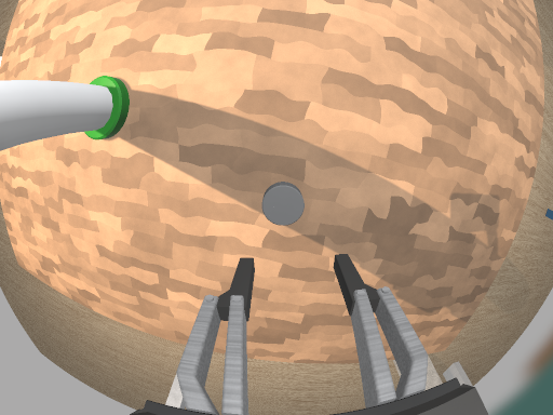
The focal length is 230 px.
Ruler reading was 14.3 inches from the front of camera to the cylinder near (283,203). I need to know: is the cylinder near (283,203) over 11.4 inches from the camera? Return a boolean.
true
